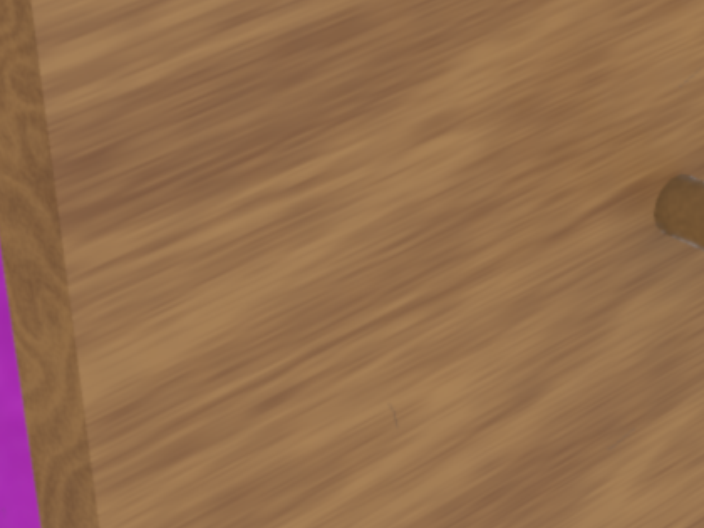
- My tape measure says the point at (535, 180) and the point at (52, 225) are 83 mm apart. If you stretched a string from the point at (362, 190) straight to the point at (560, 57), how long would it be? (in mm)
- 38 mm.
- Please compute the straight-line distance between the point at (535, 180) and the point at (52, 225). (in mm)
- 83 mm.
